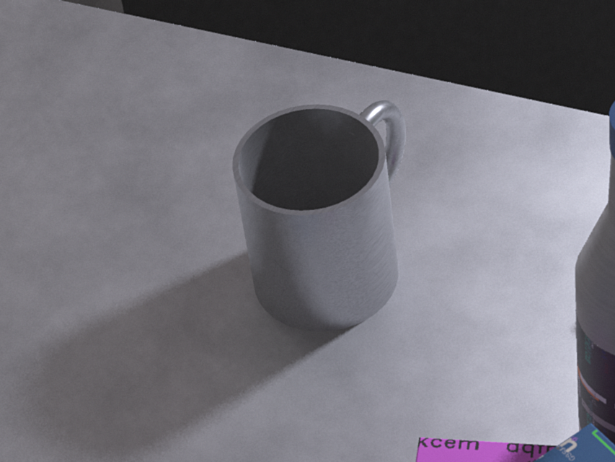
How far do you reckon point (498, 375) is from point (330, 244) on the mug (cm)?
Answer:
Around 10.5 centimetres, point to point.
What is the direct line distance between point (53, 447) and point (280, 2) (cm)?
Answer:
Approximately 68.3 centimetres.
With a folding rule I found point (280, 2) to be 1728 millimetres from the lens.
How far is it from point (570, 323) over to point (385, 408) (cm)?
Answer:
Straight line: 10.3 centimetres.
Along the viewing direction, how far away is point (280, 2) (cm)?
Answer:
The camera is 172.8 centimetres from point (280, 2).
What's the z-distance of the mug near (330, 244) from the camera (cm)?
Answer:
109.8 centimetres.
